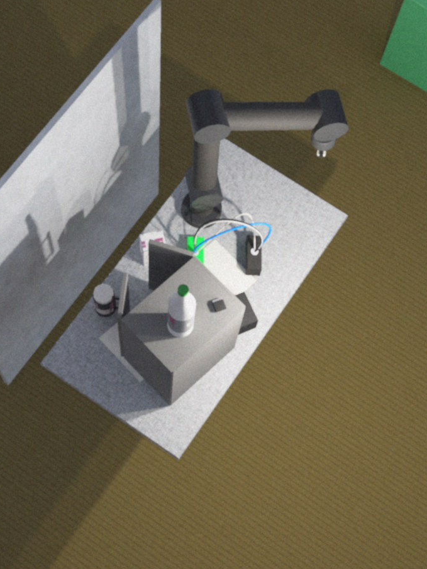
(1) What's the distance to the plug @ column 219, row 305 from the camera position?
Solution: 9.7 feet
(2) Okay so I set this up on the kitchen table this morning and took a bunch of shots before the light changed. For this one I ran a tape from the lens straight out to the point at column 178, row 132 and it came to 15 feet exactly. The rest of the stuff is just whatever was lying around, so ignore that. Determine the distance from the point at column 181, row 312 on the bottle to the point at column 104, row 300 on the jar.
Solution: 1.8 feet
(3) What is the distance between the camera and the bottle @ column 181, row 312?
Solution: 9 feet
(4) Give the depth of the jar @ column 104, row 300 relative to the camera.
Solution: 10.6 feet
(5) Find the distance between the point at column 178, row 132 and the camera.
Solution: 15 feet
